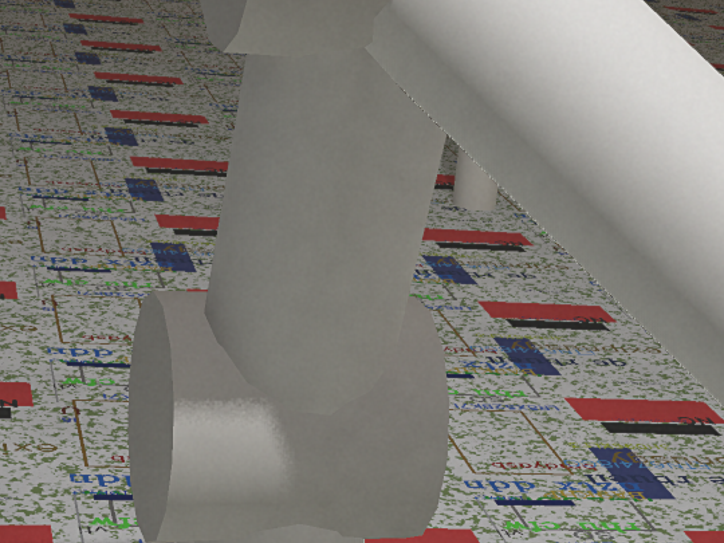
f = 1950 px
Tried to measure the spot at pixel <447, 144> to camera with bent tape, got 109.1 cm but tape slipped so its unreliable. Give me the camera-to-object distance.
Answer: about 144.7 cm
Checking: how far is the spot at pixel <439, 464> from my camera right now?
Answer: about 52.3 cm
